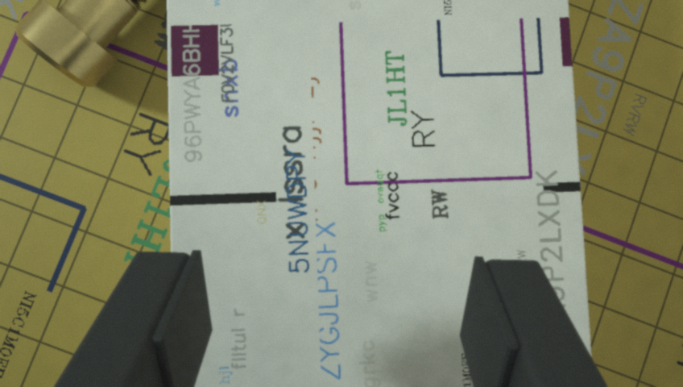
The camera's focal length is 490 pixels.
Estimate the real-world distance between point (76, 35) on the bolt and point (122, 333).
about 128 mm
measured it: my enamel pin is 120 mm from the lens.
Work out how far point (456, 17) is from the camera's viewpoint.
about 157 mm
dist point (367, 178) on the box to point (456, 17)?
about 59 mm
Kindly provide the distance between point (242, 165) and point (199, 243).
about 27 mm
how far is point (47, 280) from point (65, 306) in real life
about 12 mm
